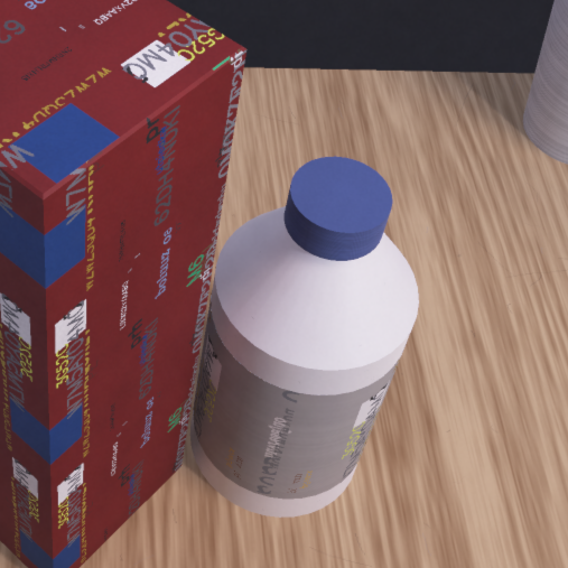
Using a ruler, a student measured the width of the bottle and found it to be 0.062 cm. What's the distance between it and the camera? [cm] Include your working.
0.062 cm can't be right, so I'll go by the picture.
Real size ~ 6.2 cm
Edge pixels: (208, 319), (401, 353)
Apparent size = sqrt((401 - 208)**2 + (353 - 319)**2) = 196 px
Focal length ~ 1110 px
Depth = focal length * real size / apparent size = 1110 * 6.2 / 196 = 35.1 cm
